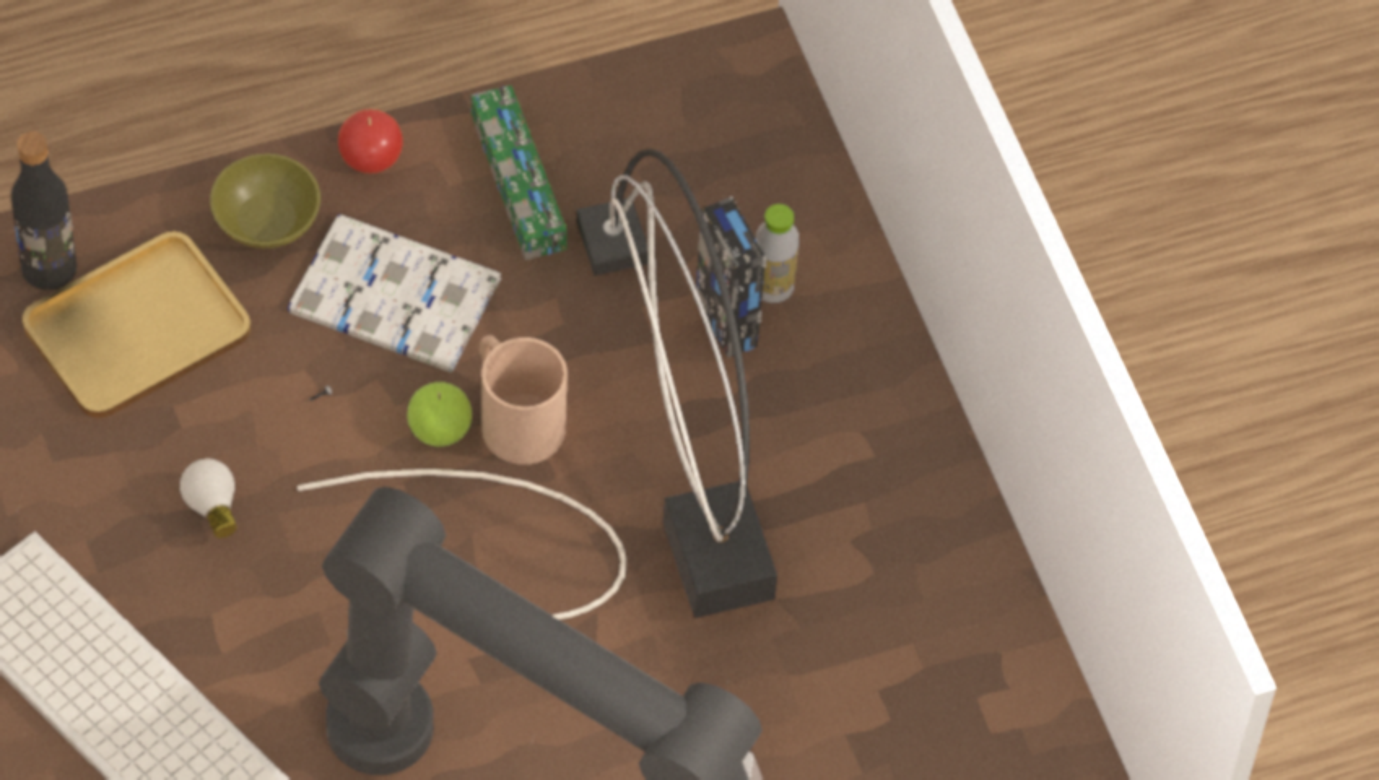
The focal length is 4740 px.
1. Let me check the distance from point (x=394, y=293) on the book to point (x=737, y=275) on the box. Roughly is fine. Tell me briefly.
Just about 0.4 meters.
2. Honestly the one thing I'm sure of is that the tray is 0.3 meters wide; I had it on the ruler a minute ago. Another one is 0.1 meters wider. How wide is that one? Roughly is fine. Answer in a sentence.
Going by the figure you gave, it's 0.4 meters.
